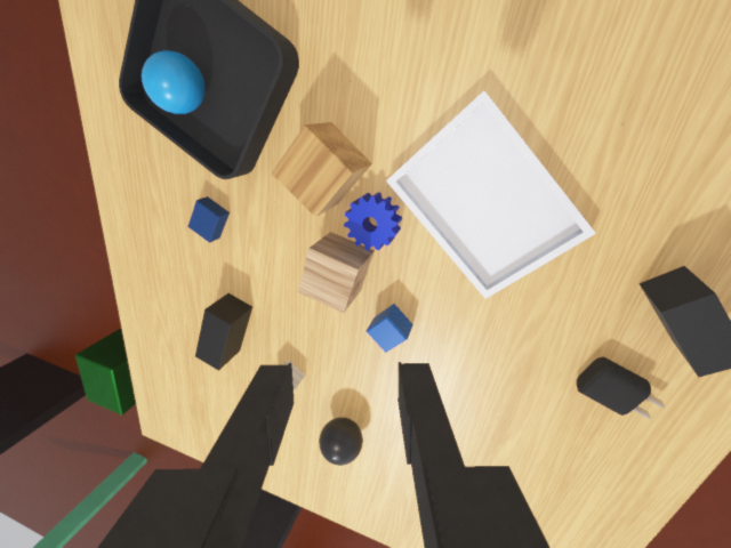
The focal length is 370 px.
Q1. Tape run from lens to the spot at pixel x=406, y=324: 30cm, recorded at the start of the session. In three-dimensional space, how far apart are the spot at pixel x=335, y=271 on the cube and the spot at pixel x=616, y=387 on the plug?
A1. 21.1cm

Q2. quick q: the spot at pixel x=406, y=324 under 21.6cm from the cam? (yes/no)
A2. No.

